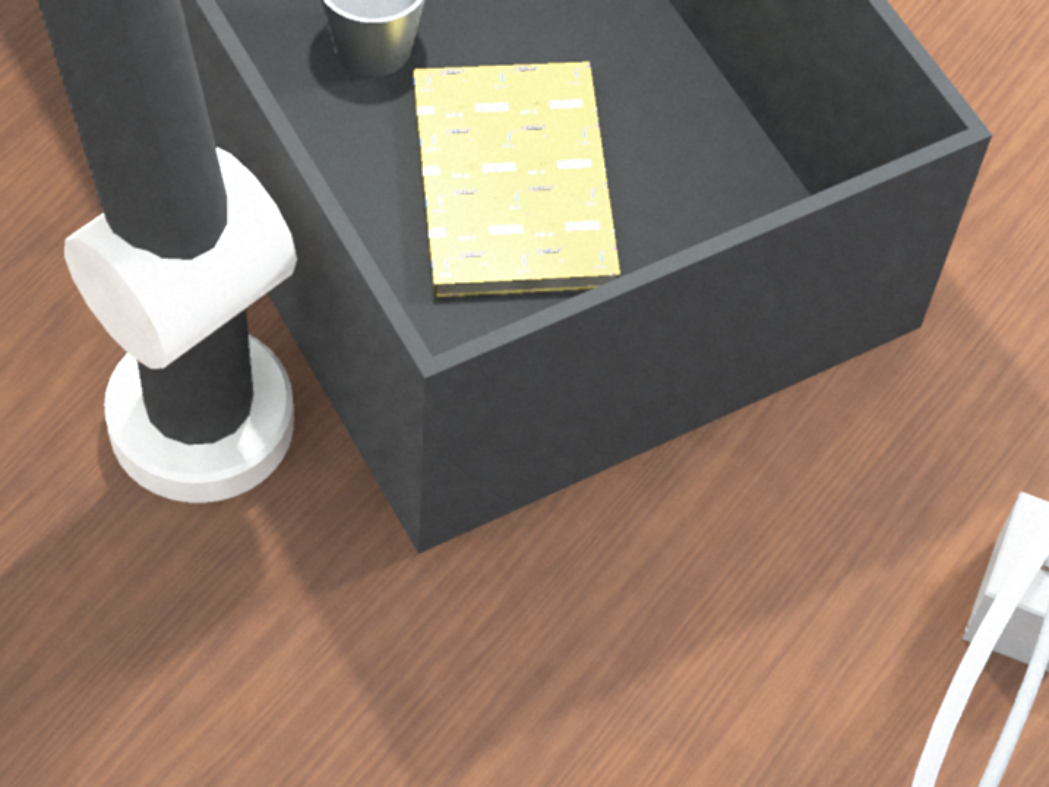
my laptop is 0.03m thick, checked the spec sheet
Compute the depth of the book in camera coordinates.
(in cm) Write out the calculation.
Actual span ≈ 13.1 cm
Edges: (423, 187), (603, 169)
Span in the image = √((603 - 423)² + (187 - 169)²) = 181 px
Focal length ≈ 2320 px
Distance = focal length · actual span / span in the image = 2320 · 13.1 / 181 = 167.9 cm
